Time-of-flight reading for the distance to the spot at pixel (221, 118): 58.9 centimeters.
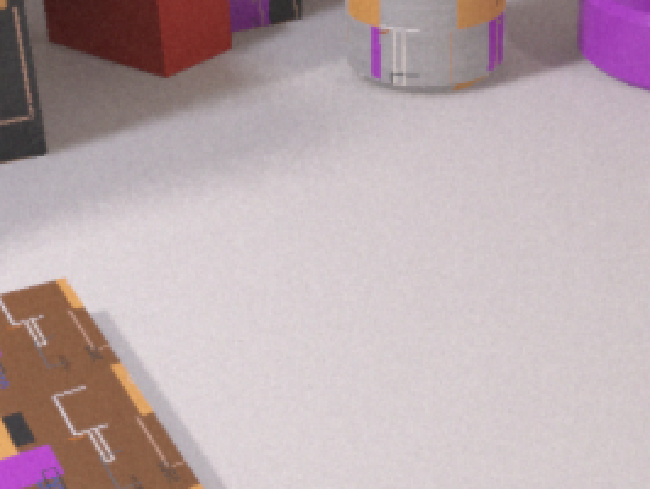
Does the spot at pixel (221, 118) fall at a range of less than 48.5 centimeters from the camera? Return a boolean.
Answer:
False
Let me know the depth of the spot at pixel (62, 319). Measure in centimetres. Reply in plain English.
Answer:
Depth: 42.9 centimeters.
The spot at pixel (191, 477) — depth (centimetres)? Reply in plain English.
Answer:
Depth: 36 centimeters.
